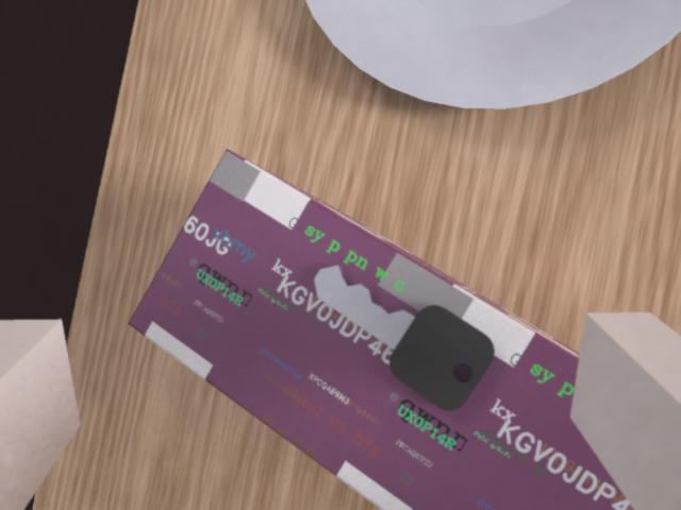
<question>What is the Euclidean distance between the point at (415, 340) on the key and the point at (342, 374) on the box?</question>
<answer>roughly 1.9 centimetres</answer>
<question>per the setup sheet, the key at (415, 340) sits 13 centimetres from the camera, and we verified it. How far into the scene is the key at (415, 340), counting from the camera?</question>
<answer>13 centimetres</answer>
